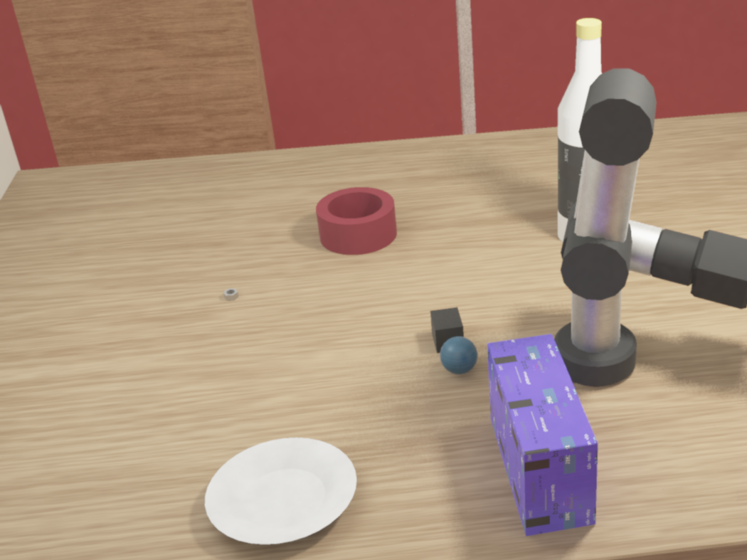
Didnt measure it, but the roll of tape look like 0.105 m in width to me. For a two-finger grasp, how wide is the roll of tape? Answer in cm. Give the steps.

Distance ~ 141.0 cm
Edges: (318, 224), (395, 217)
Size in the image = sqrt((395 - 318)**2 + (224 - 217)**2) = 77 px
Focal length ~ 1040 px
True size = distance * size in the image / focal length = 141.0 * 77 / 1040 = 10.4 cm
